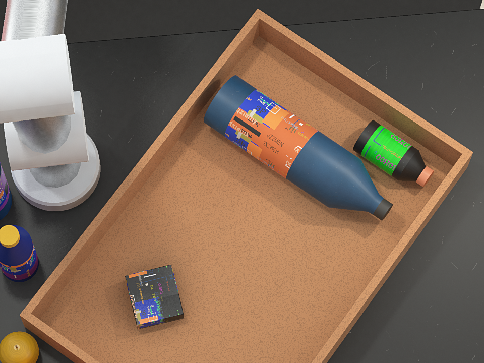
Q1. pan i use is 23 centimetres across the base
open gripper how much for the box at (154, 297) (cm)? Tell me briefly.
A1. 7 centimetres or so.

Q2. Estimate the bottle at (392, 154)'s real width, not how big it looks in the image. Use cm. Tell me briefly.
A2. I'd put it at 6 centimetres.

